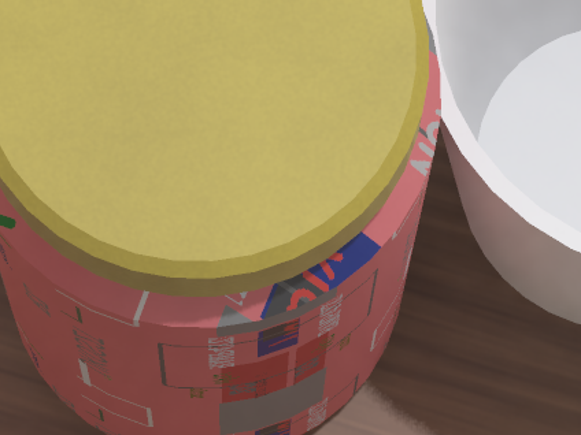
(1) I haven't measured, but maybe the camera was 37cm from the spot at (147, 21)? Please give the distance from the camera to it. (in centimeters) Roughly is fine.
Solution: 42
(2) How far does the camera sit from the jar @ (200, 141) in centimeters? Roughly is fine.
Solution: 42
